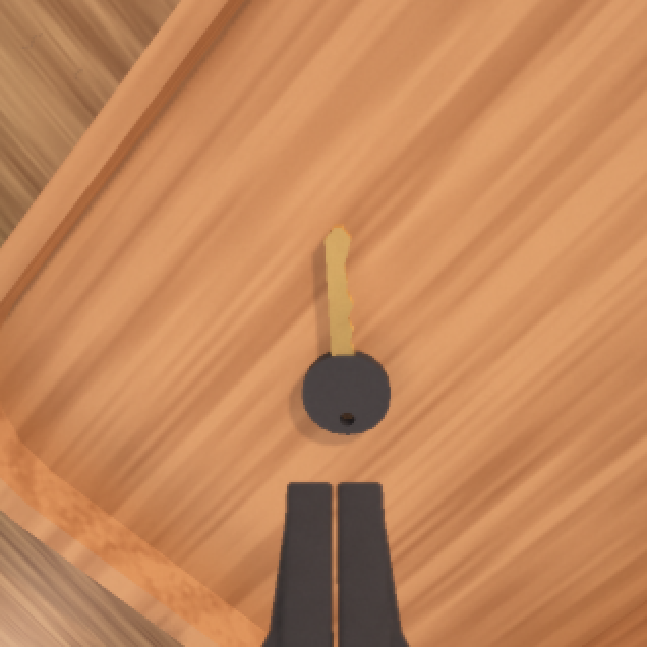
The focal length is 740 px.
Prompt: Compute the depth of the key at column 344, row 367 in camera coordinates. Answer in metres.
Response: 0.189 m

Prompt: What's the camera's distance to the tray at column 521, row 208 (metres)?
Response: 0.175 m

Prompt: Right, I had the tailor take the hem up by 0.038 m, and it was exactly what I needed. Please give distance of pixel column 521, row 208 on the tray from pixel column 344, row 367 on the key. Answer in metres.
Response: 0.058 m

